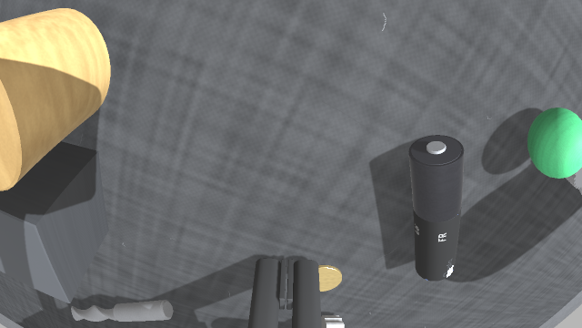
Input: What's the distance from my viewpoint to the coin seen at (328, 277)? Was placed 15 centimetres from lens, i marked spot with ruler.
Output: 15 centimetres
